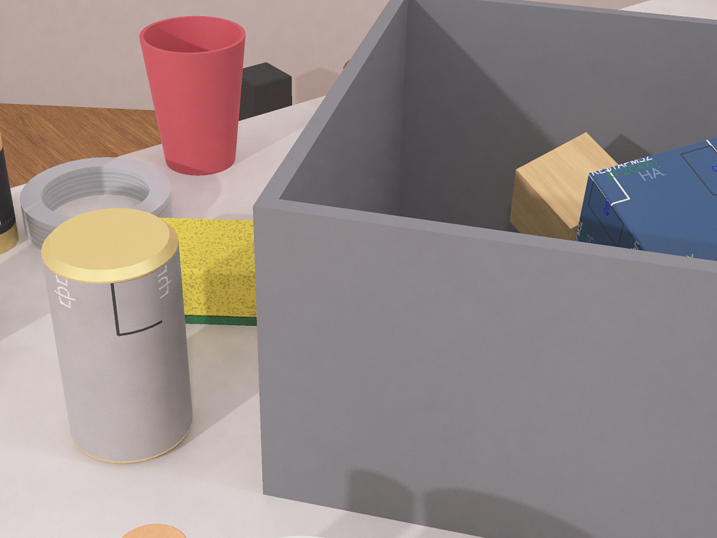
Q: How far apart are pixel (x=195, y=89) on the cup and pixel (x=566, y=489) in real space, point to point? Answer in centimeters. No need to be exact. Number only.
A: 43
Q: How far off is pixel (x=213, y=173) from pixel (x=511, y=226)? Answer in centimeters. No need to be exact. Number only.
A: 24
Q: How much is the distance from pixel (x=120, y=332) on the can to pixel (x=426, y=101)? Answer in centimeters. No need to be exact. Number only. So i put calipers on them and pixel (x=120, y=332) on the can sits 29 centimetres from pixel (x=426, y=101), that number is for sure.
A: 29
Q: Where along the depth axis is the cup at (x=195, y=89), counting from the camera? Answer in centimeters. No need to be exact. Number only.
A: 75
